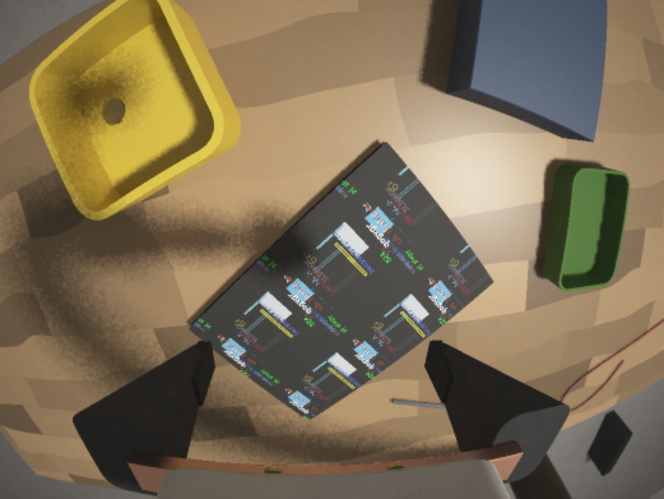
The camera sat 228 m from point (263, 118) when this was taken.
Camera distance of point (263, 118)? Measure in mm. I think there's been a mix-up: it looks like 228 millimetres, not 228 m.
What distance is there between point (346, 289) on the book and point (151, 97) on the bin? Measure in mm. Estimated: 205 millimetres.
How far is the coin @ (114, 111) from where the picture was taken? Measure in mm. It's 210 millimetres away.
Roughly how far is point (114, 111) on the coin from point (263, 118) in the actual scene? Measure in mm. It's about 115 millimetres.
